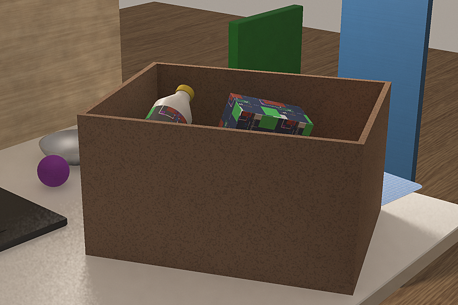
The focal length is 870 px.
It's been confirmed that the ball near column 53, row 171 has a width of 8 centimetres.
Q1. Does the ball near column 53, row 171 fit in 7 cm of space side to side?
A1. No.

